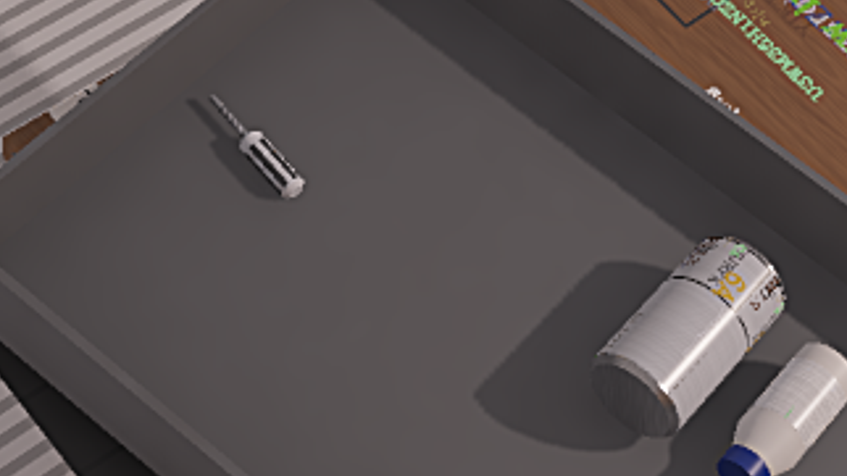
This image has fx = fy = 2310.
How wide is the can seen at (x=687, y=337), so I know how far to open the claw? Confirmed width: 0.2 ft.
0.2 ft
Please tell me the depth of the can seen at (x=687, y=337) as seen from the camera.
around 4.4 ft
